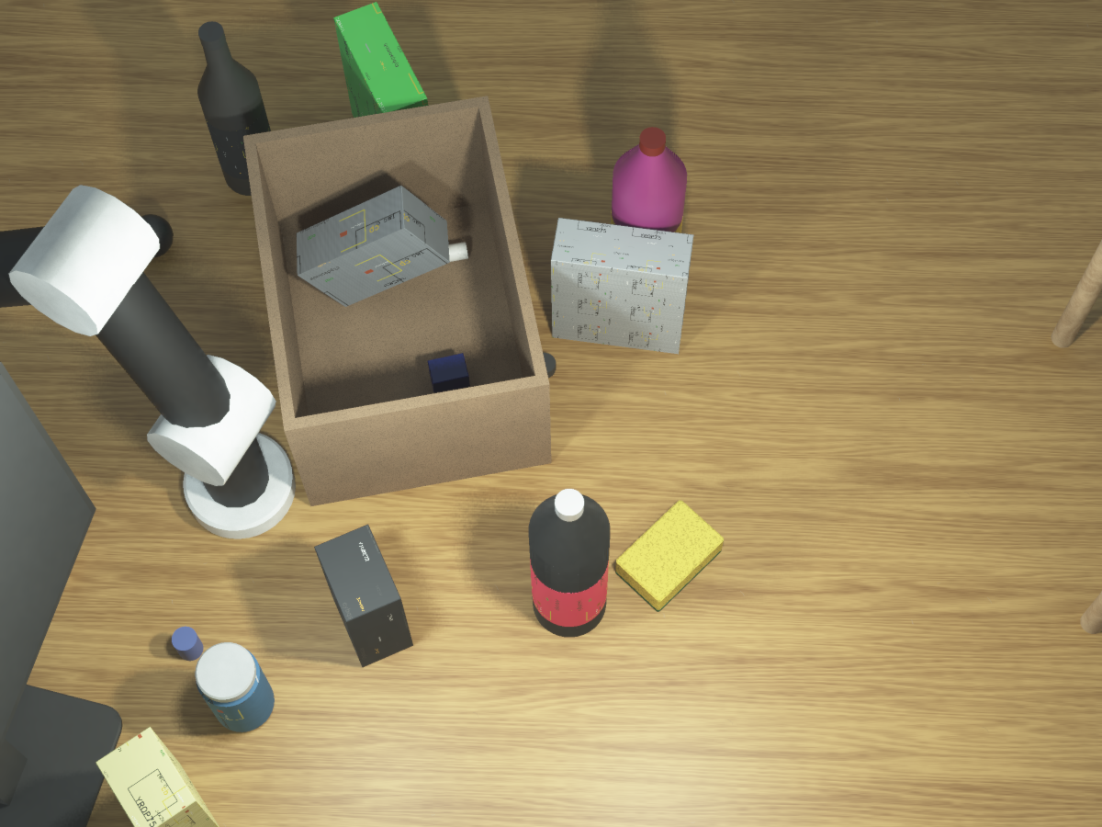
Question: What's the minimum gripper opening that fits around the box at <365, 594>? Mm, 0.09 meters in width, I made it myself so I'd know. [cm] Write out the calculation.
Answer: Actual span ≈ 9.0 cm, as given
Answer: 9.0 cm
